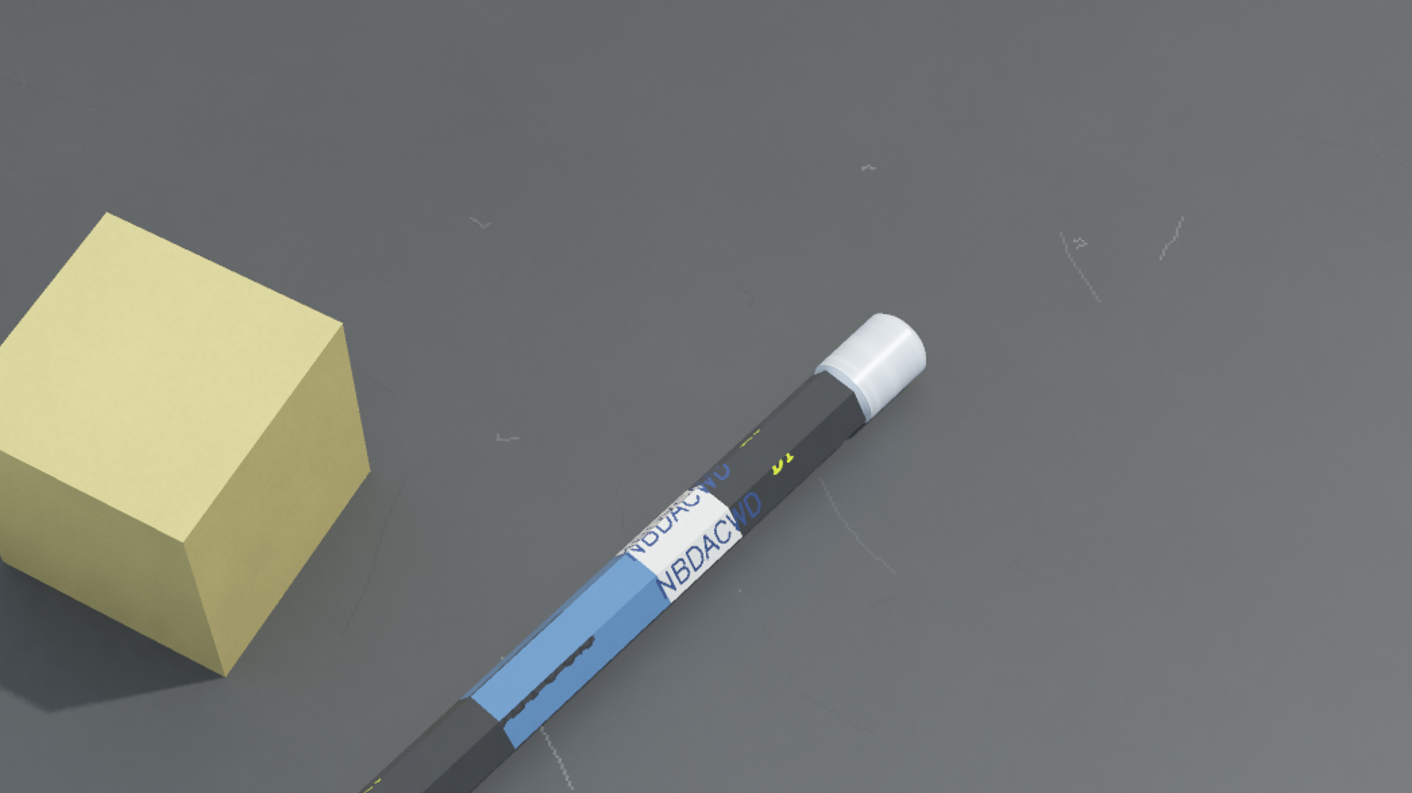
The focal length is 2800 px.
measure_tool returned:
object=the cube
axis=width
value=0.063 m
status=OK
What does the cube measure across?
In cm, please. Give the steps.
Real size = 6.3 cm, as given
There's nothing to calculate: the width is 6.3 cm.
